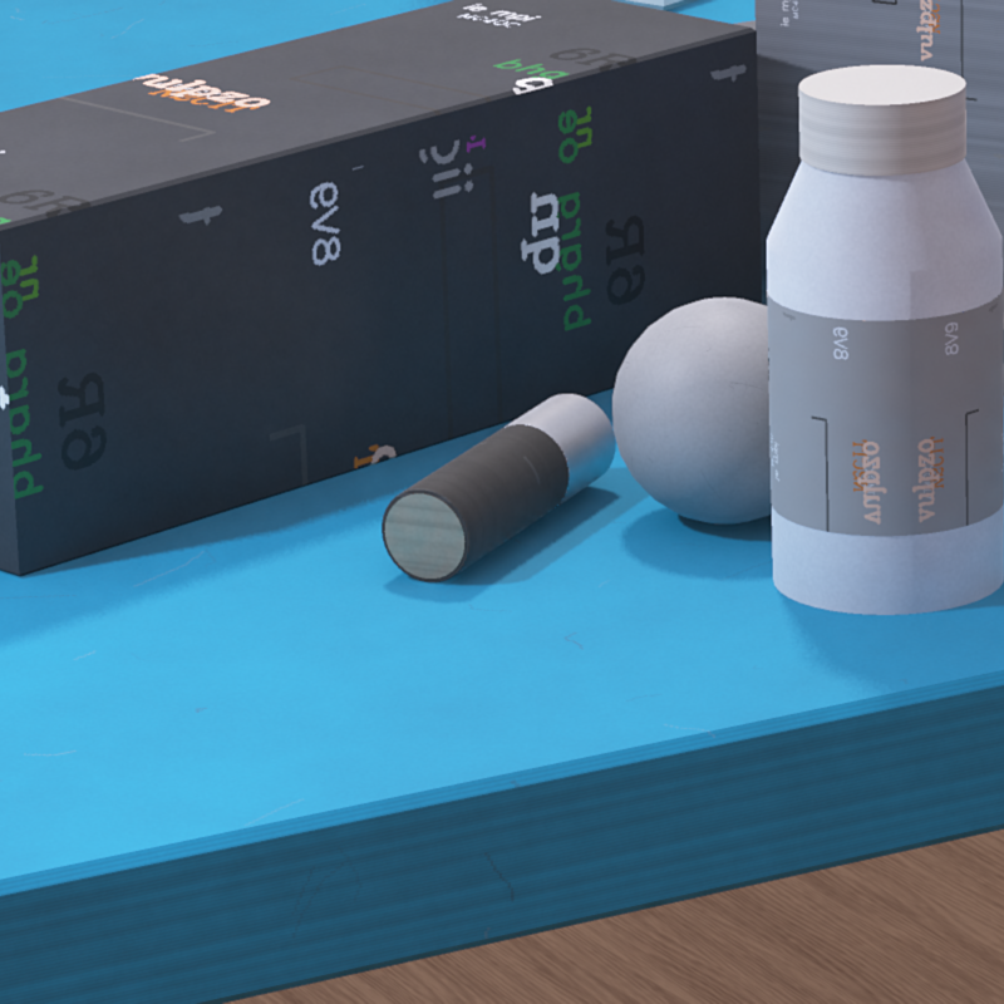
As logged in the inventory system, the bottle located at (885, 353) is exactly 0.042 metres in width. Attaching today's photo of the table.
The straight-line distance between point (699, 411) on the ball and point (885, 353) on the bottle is 0.055 metres.
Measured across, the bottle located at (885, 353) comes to 0.042 metres.
